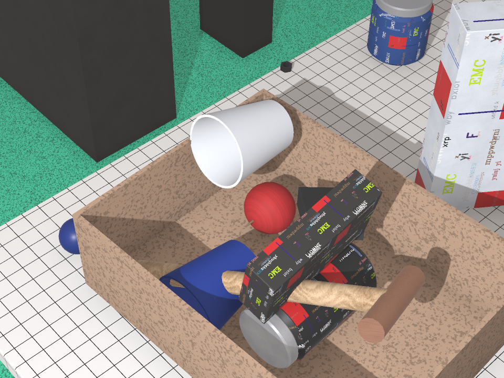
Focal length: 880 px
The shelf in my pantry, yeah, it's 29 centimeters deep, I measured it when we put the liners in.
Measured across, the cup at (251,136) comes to 7.9 centimeters.
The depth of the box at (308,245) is 85.8 centimeters.
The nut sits 132.9 centimeters from the camera.
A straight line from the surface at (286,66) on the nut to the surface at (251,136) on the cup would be 36.4 centimeters long.
